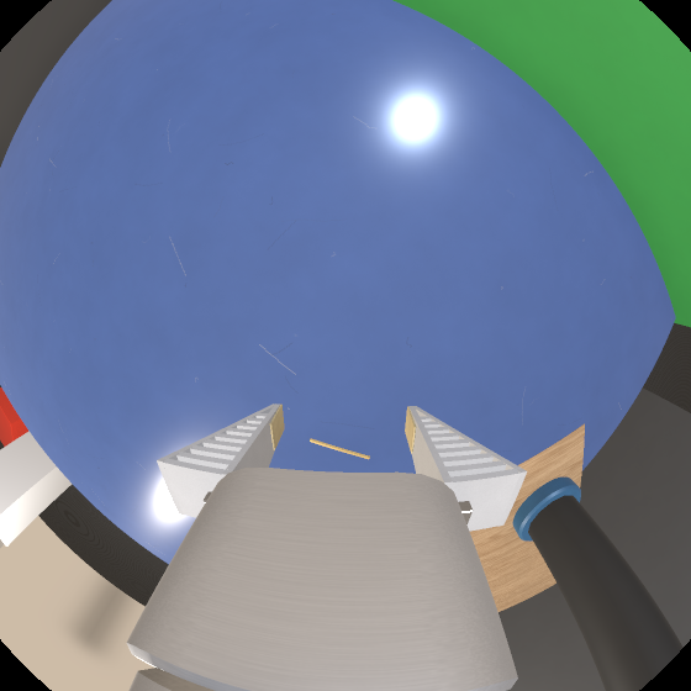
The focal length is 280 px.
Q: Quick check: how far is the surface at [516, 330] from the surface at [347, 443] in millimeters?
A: about 159 mm
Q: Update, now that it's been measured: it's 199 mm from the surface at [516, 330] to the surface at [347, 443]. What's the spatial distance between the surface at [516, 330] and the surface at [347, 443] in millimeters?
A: 199 mm
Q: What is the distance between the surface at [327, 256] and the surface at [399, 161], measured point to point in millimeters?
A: about 106 mm
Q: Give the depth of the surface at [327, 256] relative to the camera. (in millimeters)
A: about 225 mm
